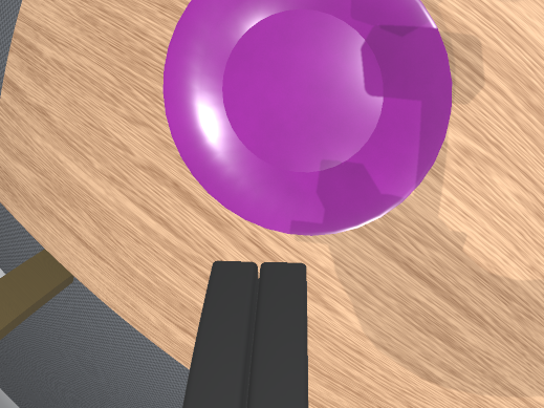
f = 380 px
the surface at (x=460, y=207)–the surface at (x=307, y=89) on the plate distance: 13 centimetres.
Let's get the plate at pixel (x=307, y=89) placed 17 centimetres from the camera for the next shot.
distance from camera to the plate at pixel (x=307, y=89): 25 centimetres.
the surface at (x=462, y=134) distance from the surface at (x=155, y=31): 24 centimetres.
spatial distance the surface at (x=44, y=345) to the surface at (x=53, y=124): 245 centimetres.
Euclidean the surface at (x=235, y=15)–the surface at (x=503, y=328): 32 centimetres.
